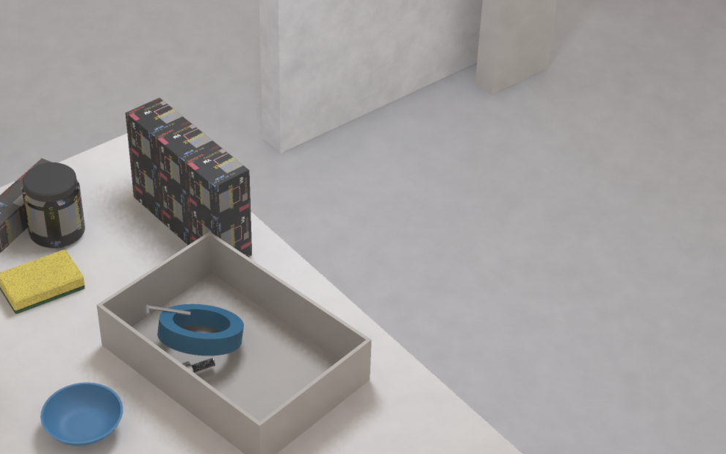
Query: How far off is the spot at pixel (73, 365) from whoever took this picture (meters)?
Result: Its depth is about 1.94 metres.
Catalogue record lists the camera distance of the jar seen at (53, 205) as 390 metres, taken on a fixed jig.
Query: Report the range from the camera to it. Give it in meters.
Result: It looks closer to 2.05 metres, so I'd double-check that 390 metres.
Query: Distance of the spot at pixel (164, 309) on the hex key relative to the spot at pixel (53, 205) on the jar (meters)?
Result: I get 0.24 metres.
